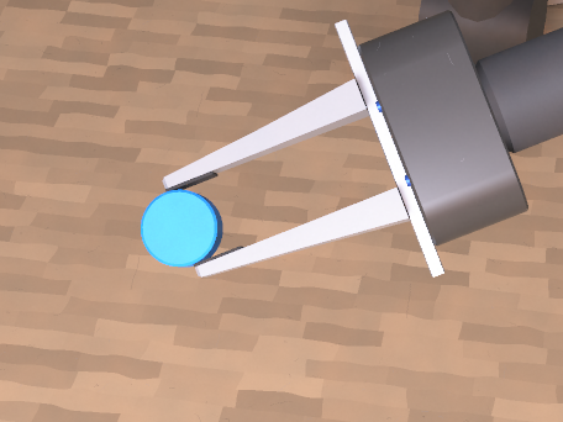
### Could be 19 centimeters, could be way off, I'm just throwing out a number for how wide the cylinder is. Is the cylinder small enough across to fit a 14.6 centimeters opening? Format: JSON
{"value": true}

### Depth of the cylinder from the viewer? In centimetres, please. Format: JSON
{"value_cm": 77.8}

